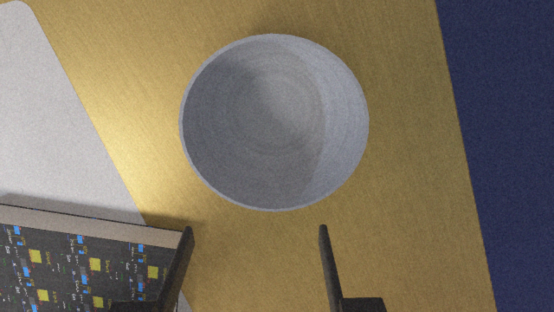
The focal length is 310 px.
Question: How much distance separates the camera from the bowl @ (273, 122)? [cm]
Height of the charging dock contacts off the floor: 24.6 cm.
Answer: Relative to the camera, the bowl @ (273, 122) sits at a depth of 30.2 cm.

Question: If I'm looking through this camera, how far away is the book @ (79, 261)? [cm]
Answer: The camera is separated from the book @ (79, 261) by 34.7 cm.

